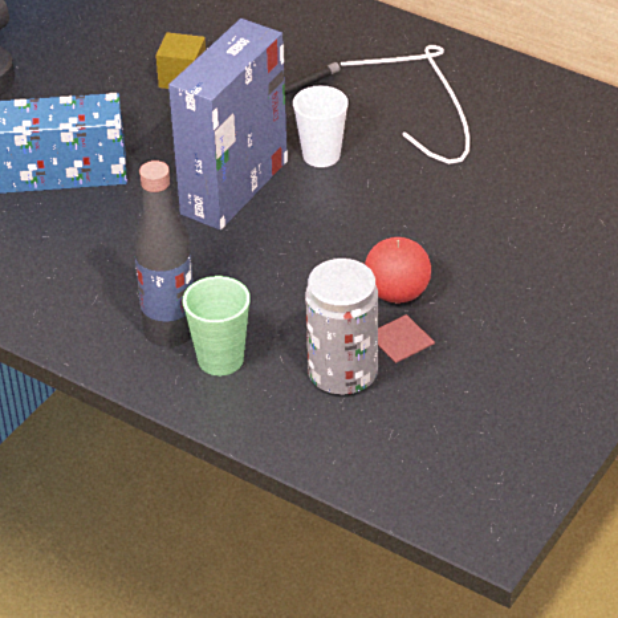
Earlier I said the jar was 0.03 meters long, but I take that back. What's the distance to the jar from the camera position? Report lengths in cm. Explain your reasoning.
Physical size ≈ 15.0 cm
Edge pixels: (342, 259), (342, 393)
Apparent size = 393 - 259 = 134 px
Focal length ≈ 1900 px
Distance from the camera = focal length × physical size / apparent size = 1900 × 15.0 / 134 = 212.7 cm
